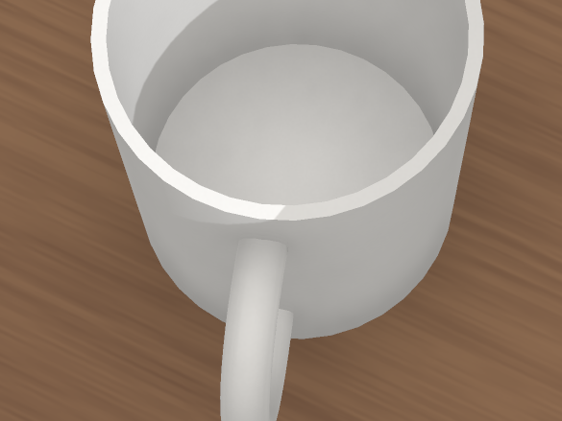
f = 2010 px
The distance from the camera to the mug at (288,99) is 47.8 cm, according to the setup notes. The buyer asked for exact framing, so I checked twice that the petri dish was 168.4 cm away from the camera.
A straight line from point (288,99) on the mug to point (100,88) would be 10.7 cm long.
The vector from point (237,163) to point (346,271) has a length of 6.9 cm.
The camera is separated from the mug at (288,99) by 47.8 cm.
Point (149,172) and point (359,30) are 10.3 cm apart.
